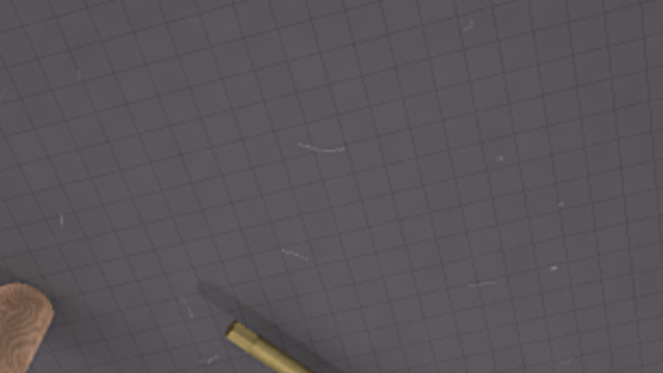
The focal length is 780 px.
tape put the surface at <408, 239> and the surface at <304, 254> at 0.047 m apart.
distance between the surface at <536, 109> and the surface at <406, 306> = 0.109 m.
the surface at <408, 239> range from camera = 0.346 m.
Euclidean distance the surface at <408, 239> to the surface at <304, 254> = 0.047 m.
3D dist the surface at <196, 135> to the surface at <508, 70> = 0.13 m.
